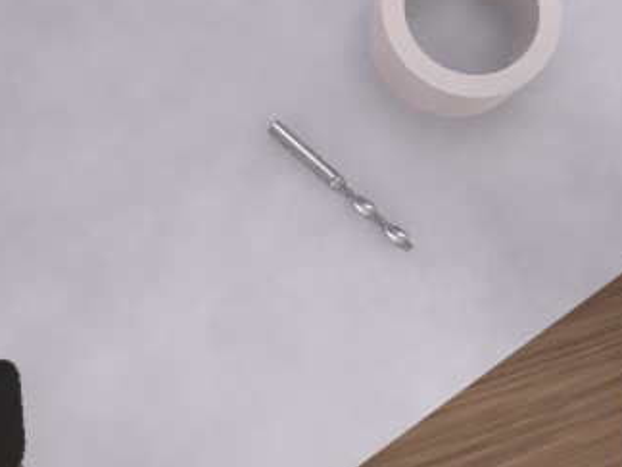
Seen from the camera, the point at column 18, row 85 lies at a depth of 42.2 cm.
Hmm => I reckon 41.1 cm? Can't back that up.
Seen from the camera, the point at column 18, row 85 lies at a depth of 42.2 cm.
